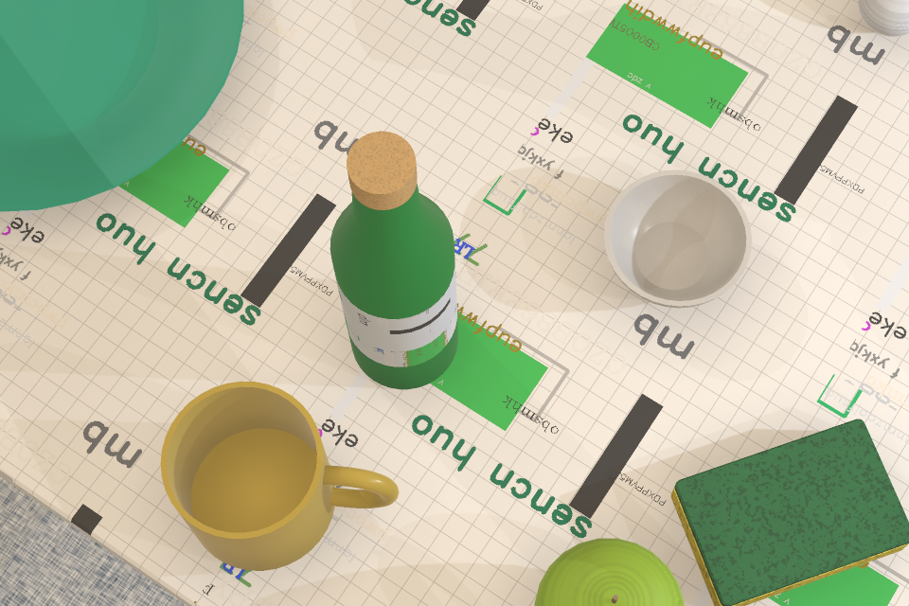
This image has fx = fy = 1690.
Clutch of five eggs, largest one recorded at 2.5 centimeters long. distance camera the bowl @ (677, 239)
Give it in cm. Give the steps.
True size ≈ 8.0 cm
Endpoints: (626, 187), (728, 289)
Apparent size = √((728 - 626)² + (289 - 187)²) = 144 px
Depth = focal length × true size / apparent size = 1690 × 8.0 / 144 = 93.9 cm
